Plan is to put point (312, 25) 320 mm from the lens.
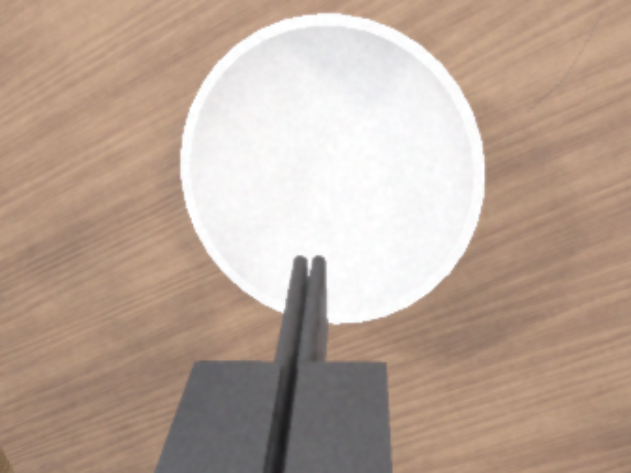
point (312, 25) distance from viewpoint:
134 mm
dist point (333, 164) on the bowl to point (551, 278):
90 mm
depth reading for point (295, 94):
172 mm
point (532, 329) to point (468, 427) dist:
48 mm
